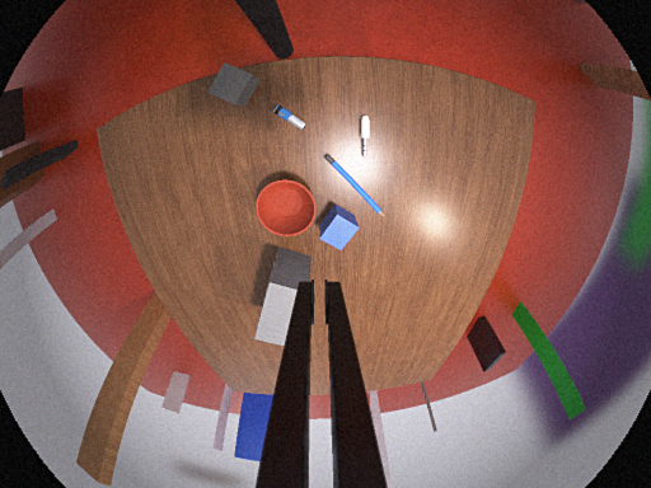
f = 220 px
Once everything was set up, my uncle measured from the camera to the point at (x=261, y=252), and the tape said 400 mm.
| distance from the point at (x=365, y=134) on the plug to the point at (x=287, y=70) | 147 mm |
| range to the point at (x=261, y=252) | 400 mm |
